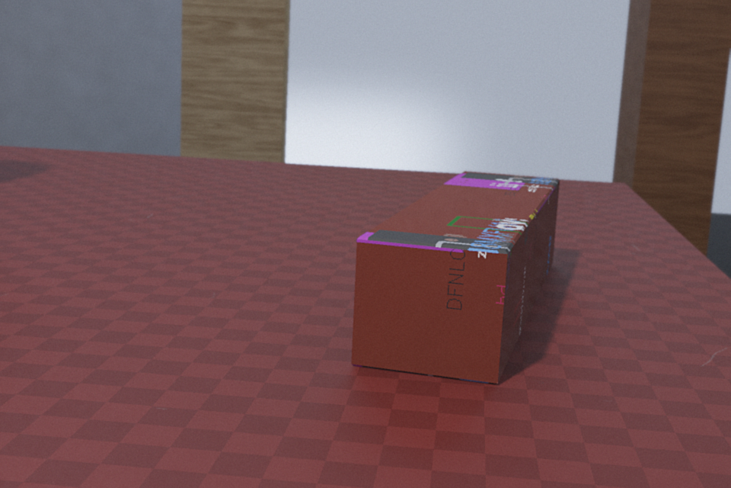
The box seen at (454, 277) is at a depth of 296mm.
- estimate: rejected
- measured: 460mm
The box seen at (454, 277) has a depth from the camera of 460mm.
